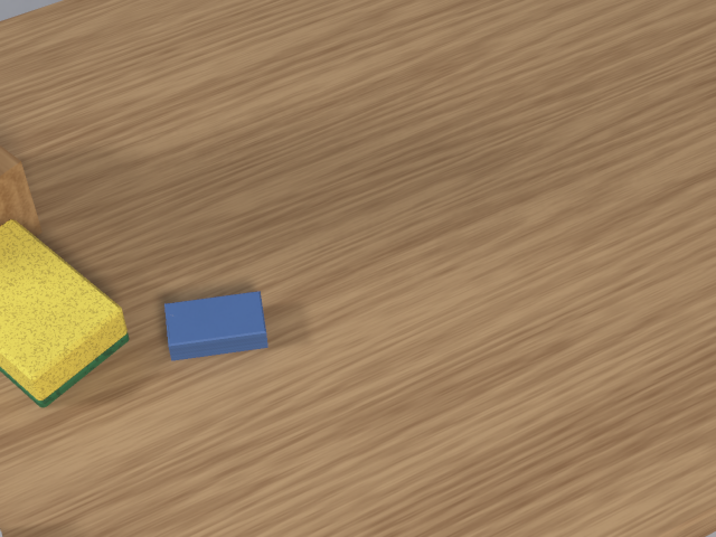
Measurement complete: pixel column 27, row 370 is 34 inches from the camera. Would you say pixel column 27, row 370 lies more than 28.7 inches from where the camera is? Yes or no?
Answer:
Yes.
